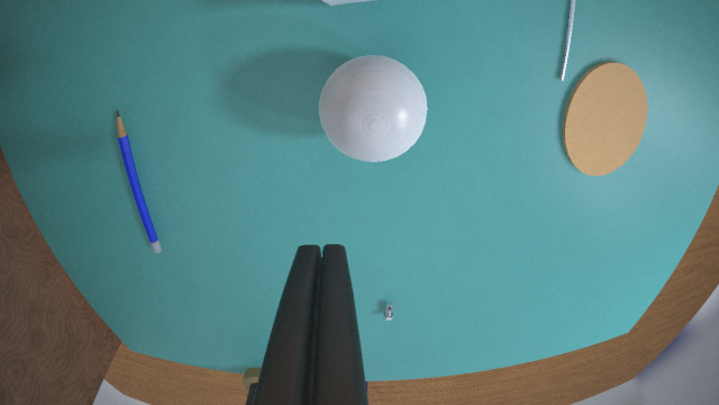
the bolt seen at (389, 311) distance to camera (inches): 11.1
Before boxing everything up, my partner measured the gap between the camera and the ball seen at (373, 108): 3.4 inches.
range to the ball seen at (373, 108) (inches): 3.4
